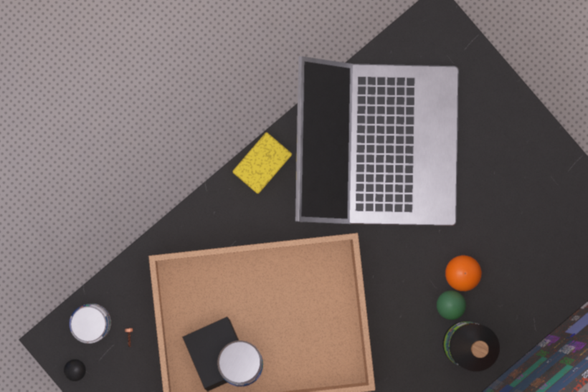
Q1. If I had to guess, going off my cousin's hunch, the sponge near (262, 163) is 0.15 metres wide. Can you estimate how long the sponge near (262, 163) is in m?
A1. 0.1 metres.

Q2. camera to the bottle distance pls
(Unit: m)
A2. 4.64 metres.

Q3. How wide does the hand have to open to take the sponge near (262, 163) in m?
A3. 0.07 metres.

